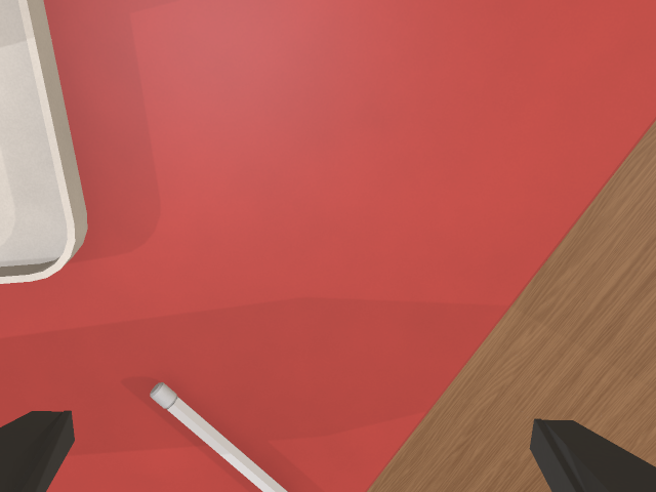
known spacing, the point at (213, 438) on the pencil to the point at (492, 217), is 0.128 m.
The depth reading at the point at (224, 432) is 0.247 m.
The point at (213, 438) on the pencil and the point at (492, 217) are 0.128 m apart.
